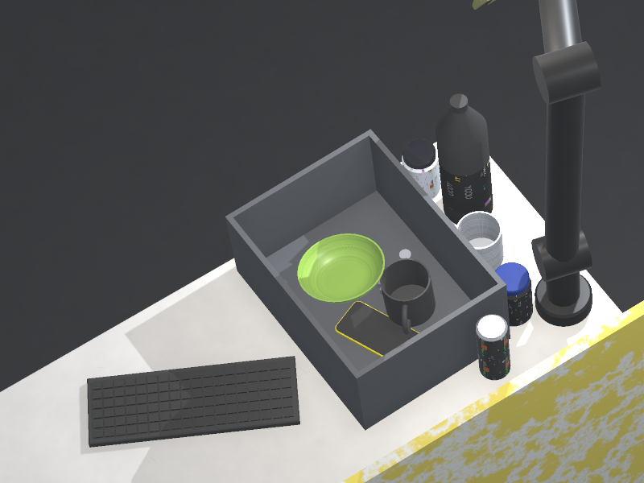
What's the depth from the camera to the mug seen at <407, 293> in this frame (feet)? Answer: It's roughly 15.7 ft from the lens.
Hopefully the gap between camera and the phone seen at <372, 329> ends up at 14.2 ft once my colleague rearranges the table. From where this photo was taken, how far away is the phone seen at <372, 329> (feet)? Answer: About 15.6 ft from the camera.
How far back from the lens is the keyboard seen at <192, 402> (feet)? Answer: Somewhere near 15.4 ft.
